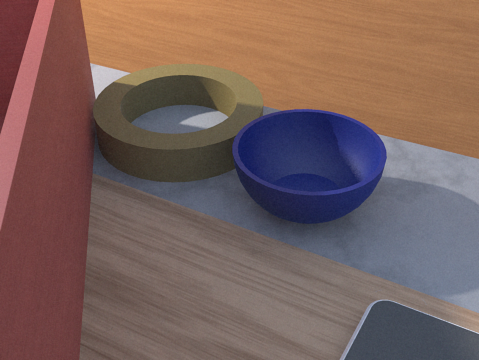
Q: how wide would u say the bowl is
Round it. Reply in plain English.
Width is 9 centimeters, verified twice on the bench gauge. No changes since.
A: 9 centimeters
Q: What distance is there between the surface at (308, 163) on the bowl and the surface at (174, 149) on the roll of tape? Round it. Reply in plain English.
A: It comes to 9 centimeters.
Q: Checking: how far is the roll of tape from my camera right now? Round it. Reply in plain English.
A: The depth is 43 centimeters.
